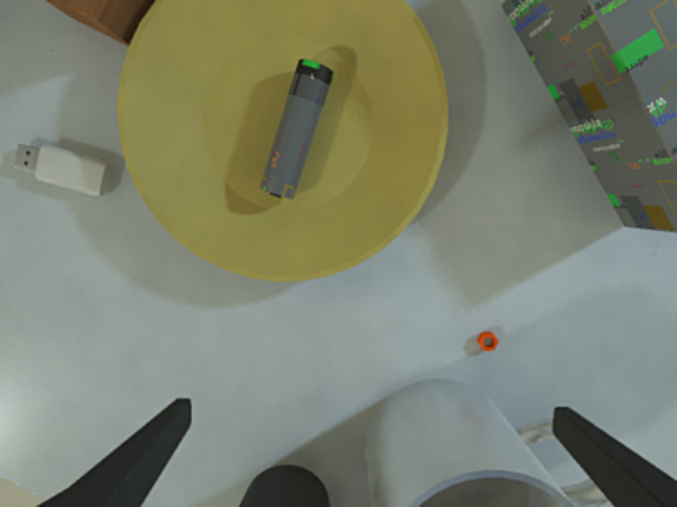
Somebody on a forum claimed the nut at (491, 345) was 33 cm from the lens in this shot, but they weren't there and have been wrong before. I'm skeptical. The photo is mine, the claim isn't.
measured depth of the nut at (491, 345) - 25 cm
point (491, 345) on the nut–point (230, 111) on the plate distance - 19 cm
